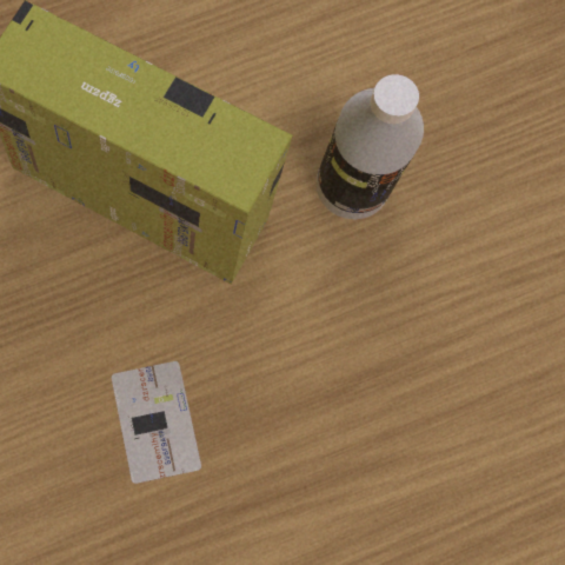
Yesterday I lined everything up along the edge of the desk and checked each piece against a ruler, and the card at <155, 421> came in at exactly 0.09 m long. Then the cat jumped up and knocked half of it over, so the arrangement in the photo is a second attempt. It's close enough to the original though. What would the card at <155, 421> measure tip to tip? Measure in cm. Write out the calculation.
True size ≈ 9.0 cm (given)
There's nothing to calculate: the length is 9.0 cm.
